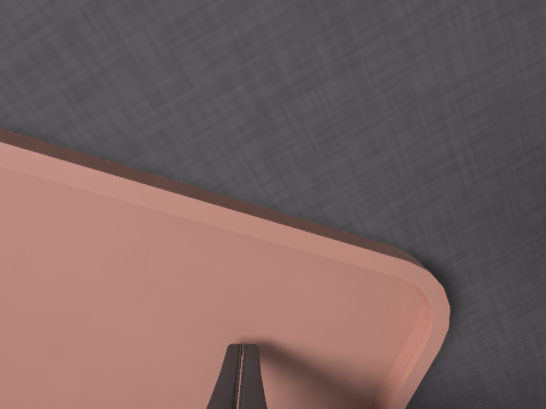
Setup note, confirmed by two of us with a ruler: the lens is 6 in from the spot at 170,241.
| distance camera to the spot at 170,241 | 6 in |
